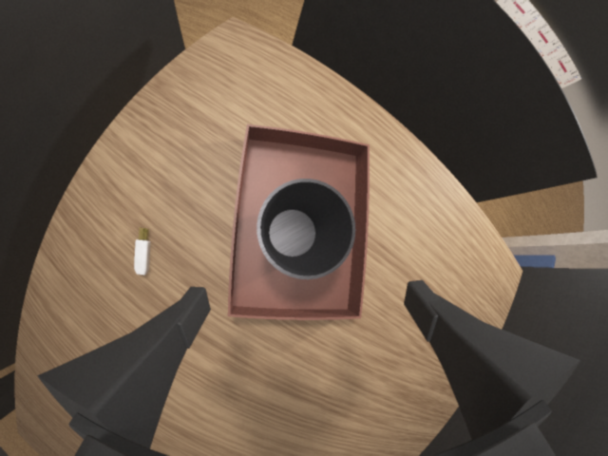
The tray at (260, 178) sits 11 inches from the camera.
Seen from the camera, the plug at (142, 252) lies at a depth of 9.2 inches.
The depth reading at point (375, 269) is 12.1 inches.
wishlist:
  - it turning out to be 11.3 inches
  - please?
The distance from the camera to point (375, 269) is 12.1 inches.
